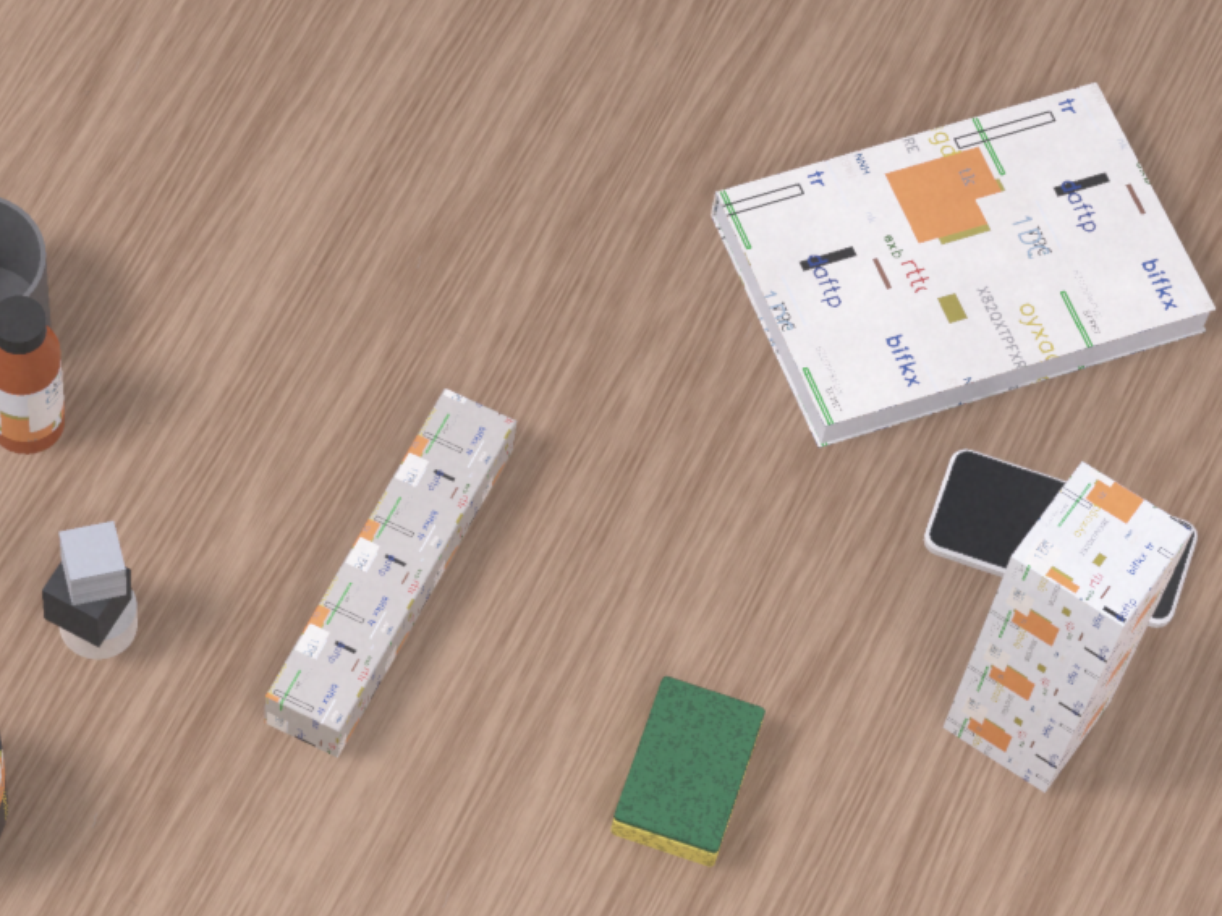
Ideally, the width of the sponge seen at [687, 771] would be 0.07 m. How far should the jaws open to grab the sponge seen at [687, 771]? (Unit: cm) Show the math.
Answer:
Depth: about 208.5 cm
Endpoints: (636, 753), (739, 787)
Apparent size = sqrt((739 - 636)^2 + (787 - 753)^2) = 108 px
Focal length: about 3870 px
True size = depth * apparent size / focal length = 208.5 * 108 / 3870 = 5.8 cm
